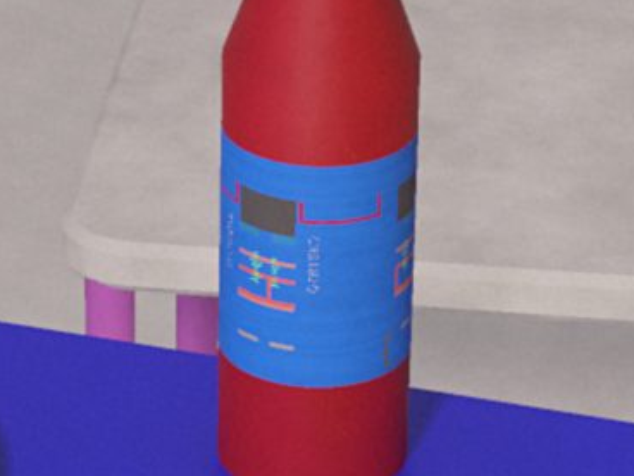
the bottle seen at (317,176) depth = 1.28 meters.
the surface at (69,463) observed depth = 1.35 meters.
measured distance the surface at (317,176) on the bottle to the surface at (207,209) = 1.1 meters.
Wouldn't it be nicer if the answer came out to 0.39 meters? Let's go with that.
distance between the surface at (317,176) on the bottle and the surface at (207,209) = 1.1 meters.
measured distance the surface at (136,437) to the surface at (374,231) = 0.12 meters.
